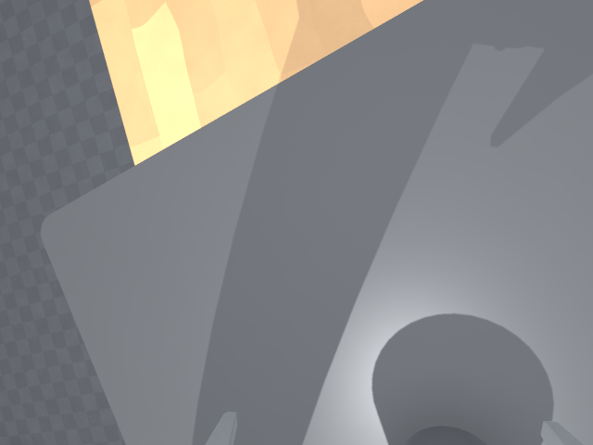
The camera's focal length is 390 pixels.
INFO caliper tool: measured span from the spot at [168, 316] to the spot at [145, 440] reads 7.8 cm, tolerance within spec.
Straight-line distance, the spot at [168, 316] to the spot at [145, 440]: 7.8 cm.
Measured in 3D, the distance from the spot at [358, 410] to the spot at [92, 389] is 93.2 cm.
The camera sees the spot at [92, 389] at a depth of 90.9 cm.
